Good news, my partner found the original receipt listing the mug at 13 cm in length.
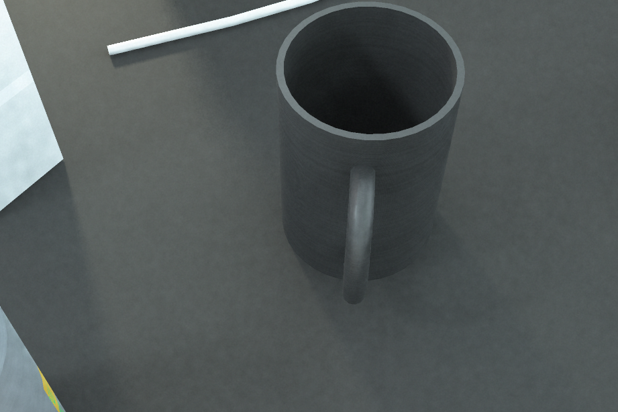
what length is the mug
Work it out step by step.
Real size ~ 13.0 cm, as given
No estimate is needed, so the answer is 13.0 cm.
